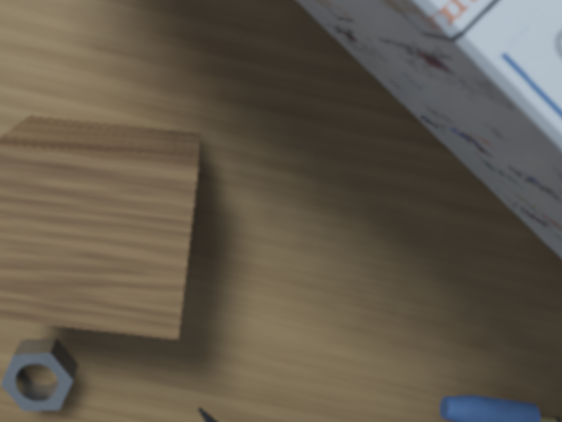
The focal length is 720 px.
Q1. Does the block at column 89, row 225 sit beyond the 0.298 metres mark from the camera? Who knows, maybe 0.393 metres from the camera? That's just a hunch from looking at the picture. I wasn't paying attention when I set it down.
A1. No.

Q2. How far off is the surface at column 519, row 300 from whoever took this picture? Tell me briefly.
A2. Roughly 0.185 metres.

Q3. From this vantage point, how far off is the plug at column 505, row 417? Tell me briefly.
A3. Its depth is about 0.185 metres.

